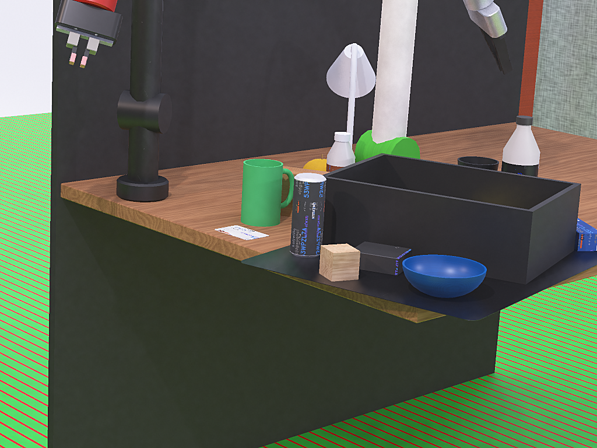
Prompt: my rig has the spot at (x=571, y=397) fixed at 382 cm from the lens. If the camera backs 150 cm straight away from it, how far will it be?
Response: That comes to 532 cm.

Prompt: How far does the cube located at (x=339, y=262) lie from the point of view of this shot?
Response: It's 227 cm away.

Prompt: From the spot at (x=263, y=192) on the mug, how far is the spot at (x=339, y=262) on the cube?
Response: I get 35 cm.

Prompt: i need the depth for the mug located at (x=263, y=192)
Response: The camera is 257 cm from the mug located at (x=263, y=192).

